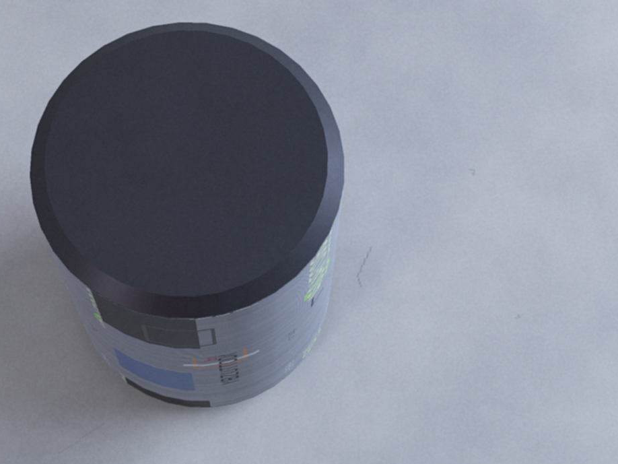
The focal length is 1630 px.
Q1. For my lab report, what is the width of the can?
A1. 7.3 cm

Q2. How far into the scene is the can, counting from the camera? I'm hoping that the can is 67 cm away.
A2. 37.6 cm

